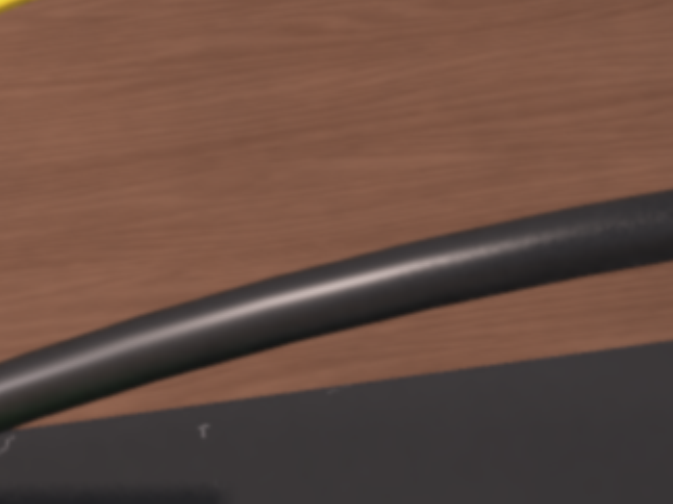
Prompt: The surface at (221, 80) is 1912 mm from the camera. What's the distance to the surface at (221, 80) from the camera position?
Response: 1912 mm

